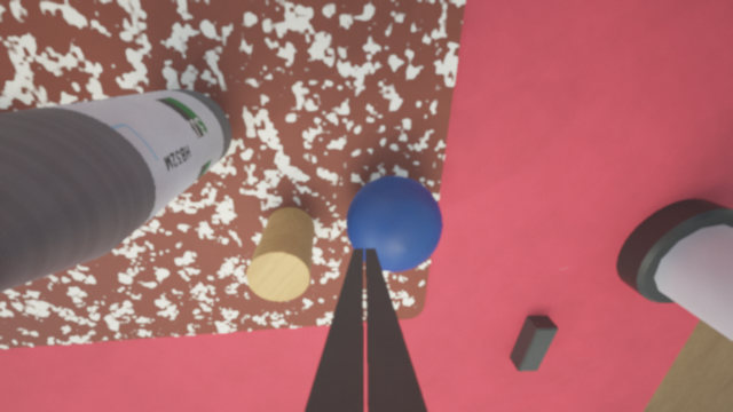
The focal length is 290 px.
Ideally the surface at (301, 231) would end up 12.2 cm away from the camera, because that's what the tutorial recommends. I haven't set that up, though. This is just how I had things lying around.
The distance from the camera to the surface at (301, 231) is 17.2 cm.
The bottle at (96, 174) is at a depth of 7.5 cm.
